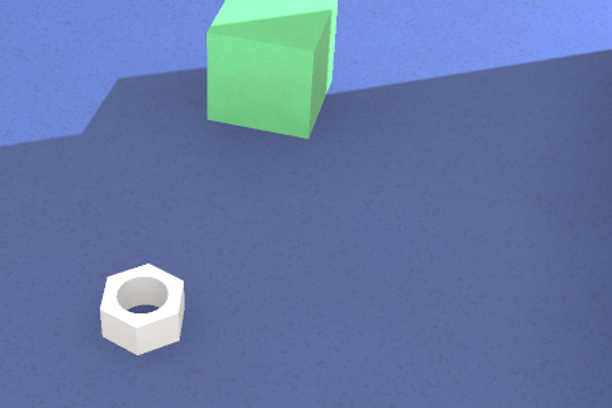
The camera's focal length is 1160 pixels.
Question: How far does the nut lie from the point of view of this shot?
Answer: 298 mm.

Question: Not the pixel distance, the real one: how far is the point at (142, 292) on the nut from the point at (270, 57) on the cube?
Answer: 84 mm.

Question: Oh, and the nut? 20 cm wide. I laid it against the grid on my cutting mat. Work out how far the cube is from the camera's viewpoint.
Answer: 344 mm.

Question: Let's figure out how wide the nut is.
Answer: About 20 mm, going by the photo. Is 20 cm a typo?

